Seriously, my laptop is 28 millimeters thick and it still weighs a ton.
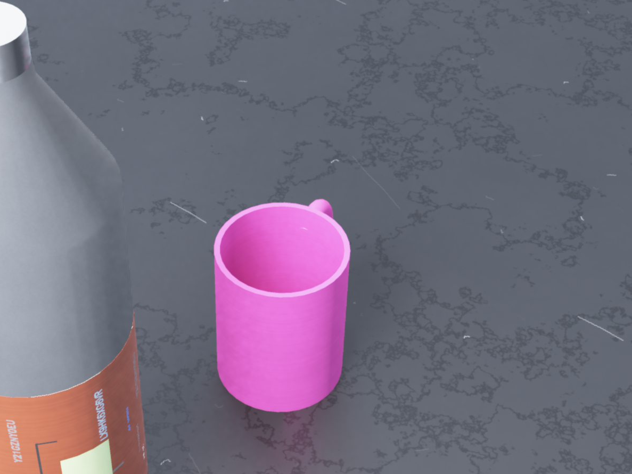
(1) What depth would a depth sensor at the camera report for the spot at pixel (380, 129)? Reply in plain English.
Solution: Along the camera's viewing axis, the spot at pixel (380, 129) is 938 millimeters out.
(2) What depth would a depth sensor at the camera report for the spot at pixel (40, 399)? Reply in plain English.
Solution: Relative to the camera, the spot at pixel (40, 399) sits at a depth of 558 millimeters.
